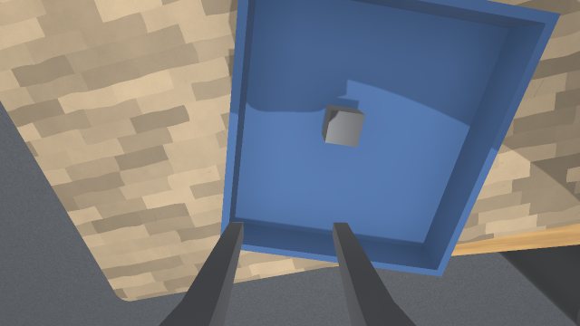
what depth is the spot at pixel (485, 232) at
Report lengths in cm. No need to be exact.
Roughly 29 centimeters from the viewpoint.
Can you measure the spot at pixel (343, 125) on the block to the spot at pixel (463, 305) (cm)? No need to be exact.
The distance is about 187 centimeters.
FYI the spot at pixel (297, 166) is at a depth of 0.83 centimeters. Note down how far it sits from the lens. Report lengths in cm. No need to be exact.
That 0.83 centimeters doesn't fit this picture. I'd estimate 26 centimeters.
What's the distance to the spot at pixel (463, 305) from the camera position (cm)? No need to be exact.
Its depth is about 157 centimeters.
